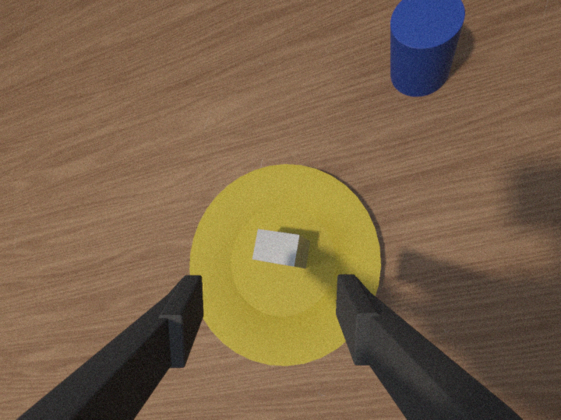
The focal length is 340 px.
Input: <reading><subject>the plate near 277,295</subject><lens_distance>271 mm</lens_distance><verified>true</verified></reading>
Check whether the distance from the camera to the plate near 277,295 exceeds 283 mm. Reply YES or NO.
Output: NO
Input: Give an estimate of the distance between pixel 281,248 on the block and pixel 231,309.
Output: Straight line: 74 mm.
